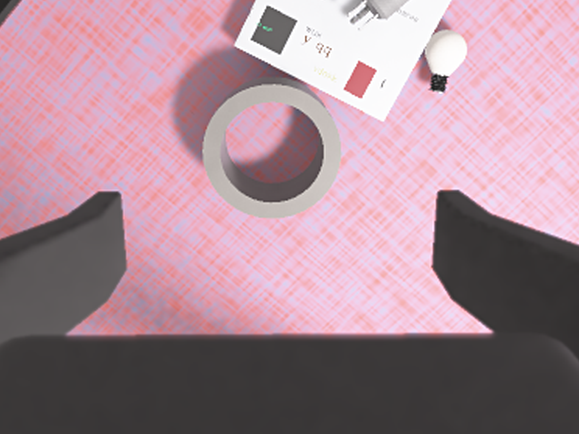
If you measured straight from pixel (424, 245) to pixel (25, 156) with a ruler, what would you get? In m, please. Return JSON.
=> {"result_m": 0.341}
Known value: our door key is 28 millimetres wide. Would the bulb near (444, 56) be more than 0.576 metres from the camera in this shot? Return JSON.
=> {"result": false}
